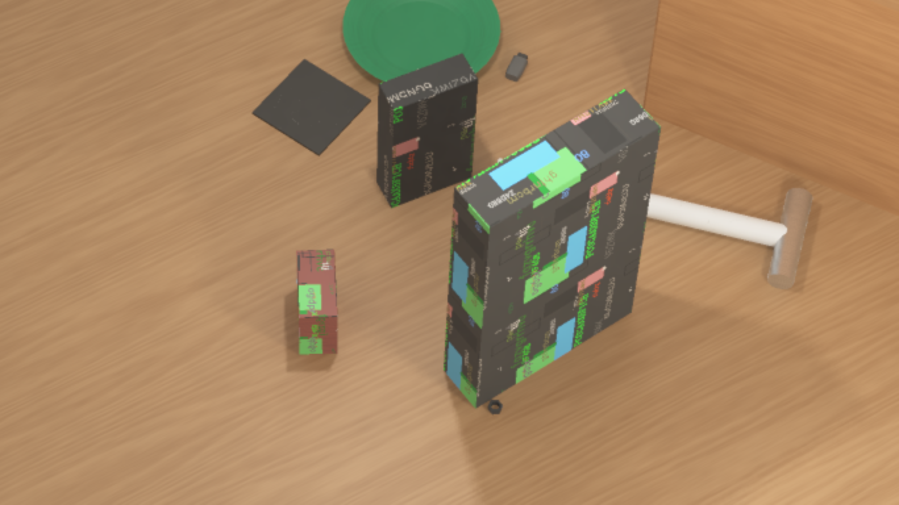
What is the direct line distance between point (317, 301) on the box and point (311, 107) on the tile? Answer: roughly 0.3 meters
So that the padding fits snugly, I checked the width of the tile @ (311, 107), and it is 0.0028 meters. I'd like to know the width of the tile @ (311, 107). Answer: I think there's been a mix-up: it looks like 0.09 meters, not 0.0028 meters.
